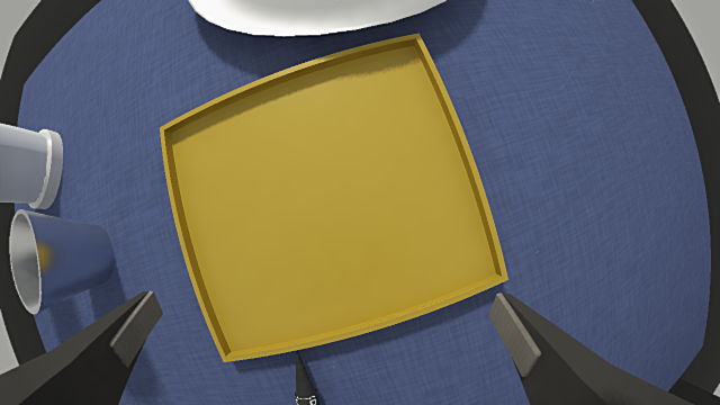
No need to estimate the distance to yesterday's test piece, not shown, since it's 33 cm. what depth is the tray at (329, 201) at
16.7 cm
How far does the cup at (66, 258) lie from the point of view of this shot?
11.4 cm
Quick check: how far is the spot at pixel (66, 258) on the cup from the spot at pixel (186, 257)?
9.8 cm
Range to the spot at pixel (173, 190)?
16.1 cm
